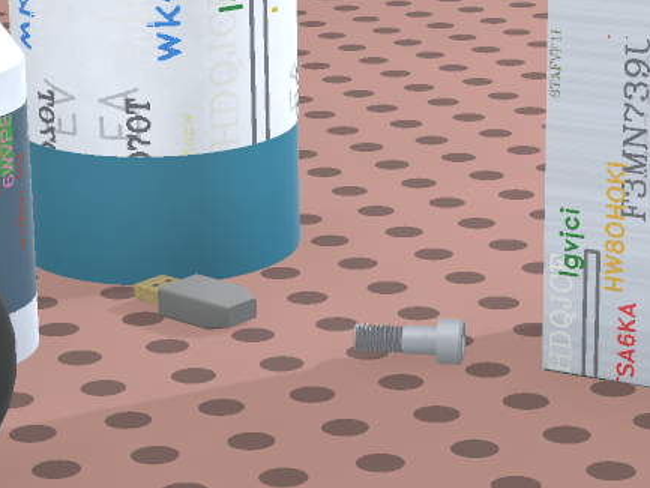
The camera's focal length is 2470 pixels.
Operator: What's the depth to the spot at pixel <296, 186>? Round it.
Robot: 77 cm.
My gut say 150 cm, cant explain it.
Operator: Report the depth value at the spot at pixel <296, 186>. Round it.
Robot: 77 cm.
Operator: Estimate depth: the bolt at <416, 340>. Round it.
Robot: 67 cm.
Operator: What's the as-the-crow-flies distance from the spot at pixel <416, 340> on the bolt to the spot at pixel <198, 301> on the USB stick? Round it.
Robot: 7 cm.
